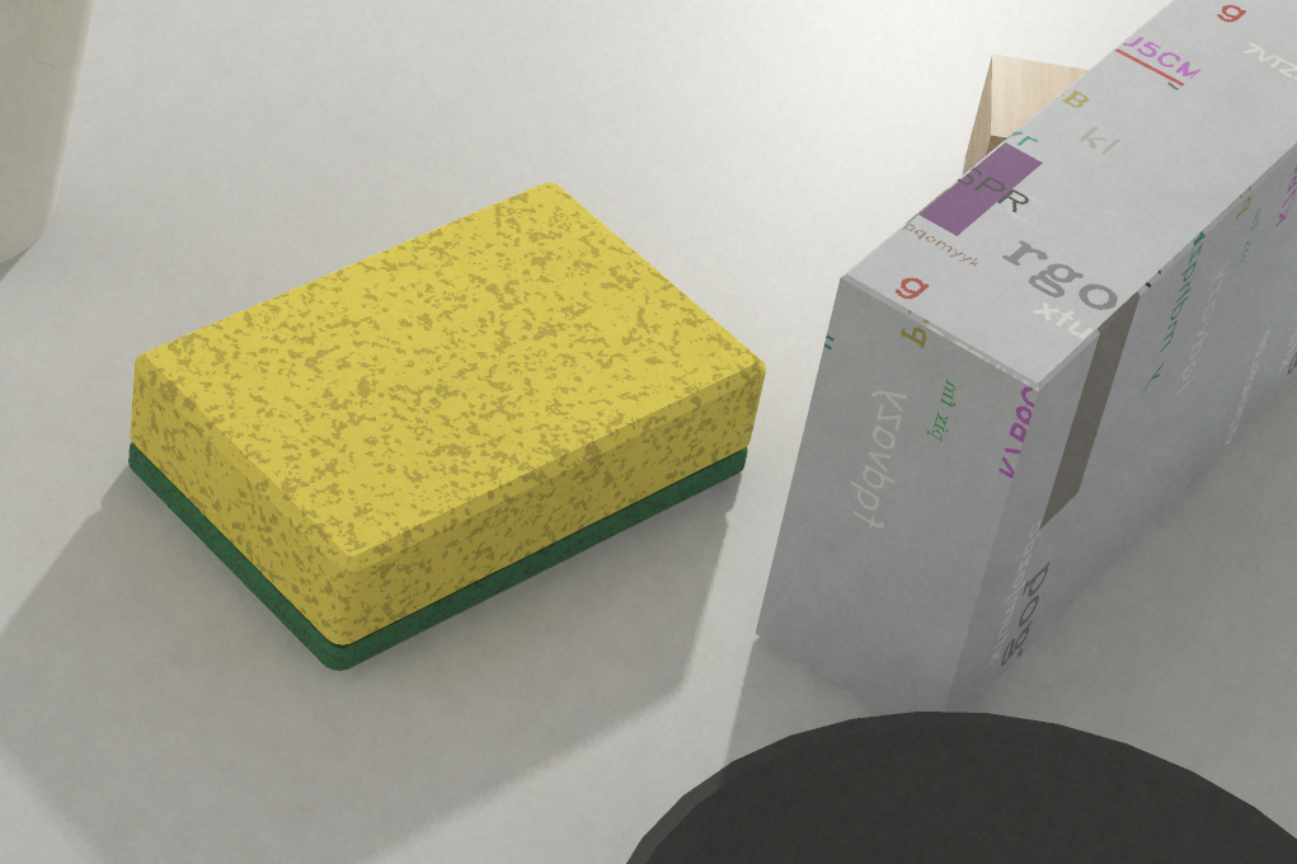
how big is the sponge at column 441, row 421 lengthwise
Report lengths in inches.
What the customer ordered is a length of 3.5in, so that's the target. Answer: Along its longest axis, the sponge at column 441, row 421 measures 4.3in.
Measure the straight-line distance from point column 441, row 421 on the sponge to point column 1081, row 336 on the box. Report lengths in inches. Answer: The Euclidean distance from point column 441, row 421 on the sponge to point column 1081, row 336 on the box measures 5in.
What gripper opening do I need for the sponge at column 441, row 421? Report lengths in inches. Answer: Width-wise, the sponge at column 441, row 421 comes in at 2.9in.
